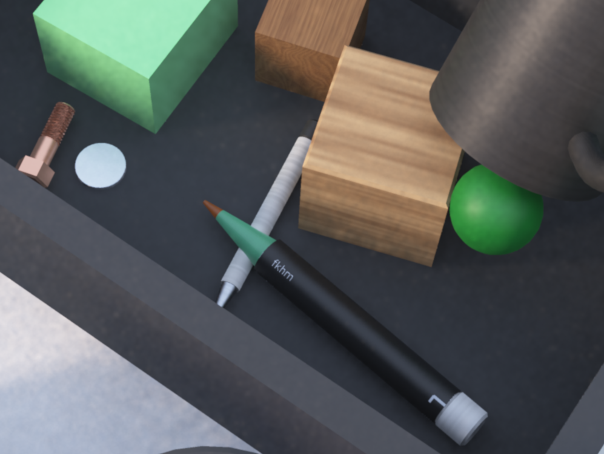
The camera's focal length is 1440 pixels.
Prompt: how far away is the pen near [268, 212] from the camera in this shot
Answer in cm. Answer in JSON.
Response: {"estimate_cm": 53.1}

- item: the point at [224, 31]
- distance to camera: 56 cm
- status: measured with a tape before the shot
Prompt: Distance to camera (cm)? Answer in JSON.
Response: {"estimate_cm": 56}

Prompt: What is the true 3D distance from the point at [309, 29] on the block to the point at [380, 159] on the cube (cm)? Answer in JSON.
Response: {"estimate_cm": 6.9}

